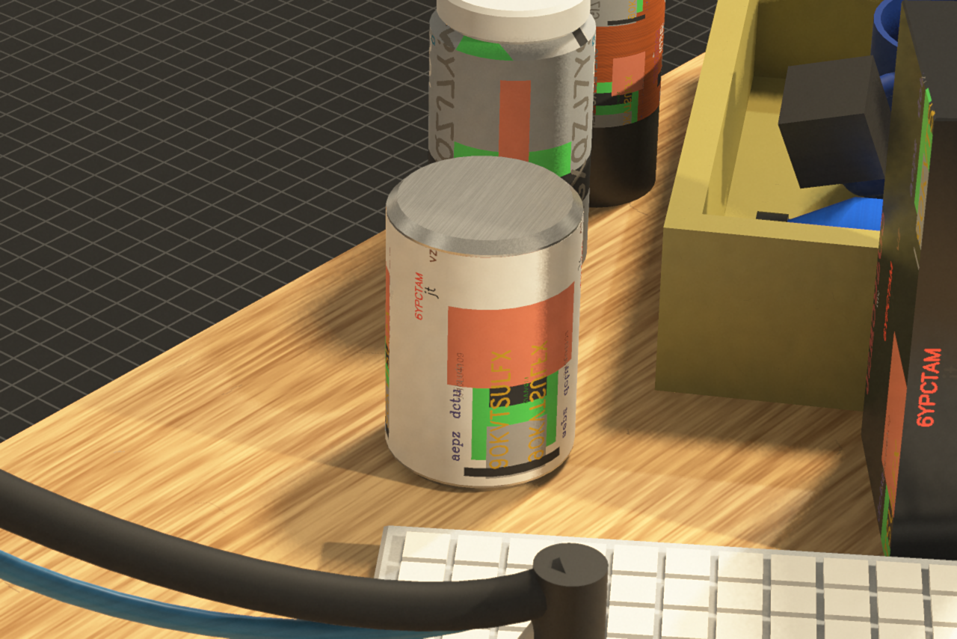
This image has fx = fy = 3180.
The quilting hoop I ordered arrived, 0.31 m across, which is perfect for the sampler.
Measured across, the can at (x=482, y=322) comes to 0.073 m.
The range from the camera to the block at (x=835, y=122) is 1.307 m.
